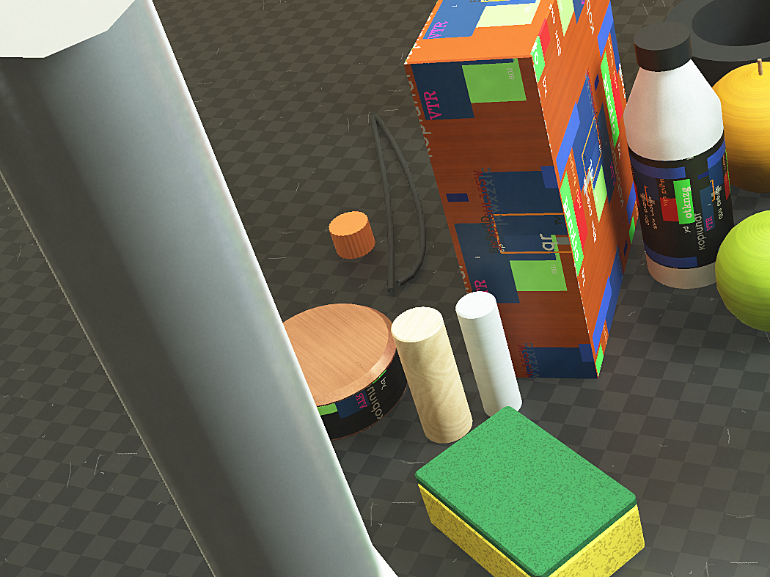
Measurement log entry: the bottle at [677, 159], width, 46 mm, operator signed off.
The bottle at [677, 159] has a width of 46 mm.
